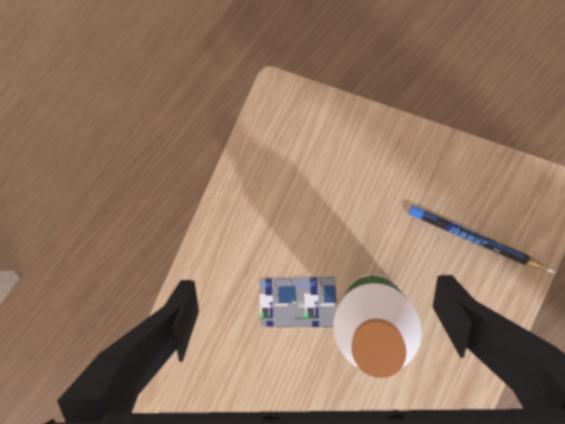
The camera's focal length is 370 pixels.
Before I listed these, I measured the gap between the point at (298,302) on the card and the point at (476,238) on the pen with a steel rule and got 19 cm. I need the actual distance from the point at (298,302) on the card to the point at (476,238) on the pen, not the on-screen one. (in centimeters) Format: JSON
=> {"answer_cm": 19}
